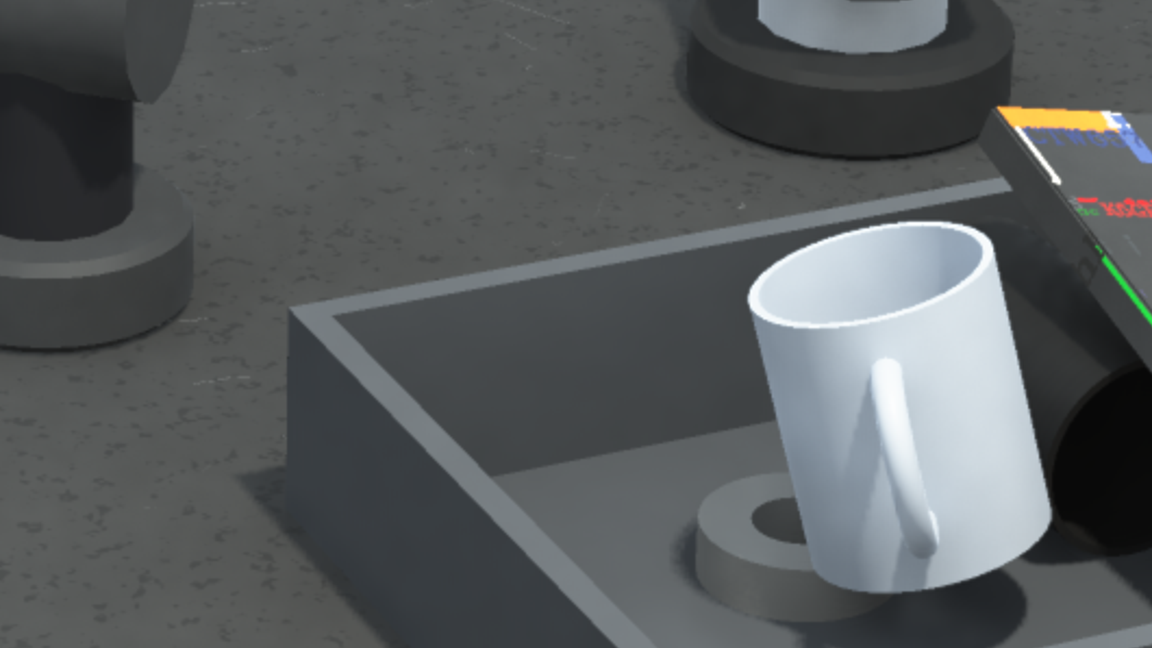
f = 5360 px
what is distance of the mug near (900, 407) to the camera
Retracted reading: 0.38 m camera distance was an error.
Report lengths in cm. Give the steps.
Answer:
Physical span ≈ 7.7 cm
Edge pixels: (780, 434), (1020, 381)
Apparent span = √((1020 − 780)² + (434 − 381)²) = 246 px
Distance from the camera = focal length × physical span / apparent span = 5360 × 7.7 / 246 = 167.8 cm
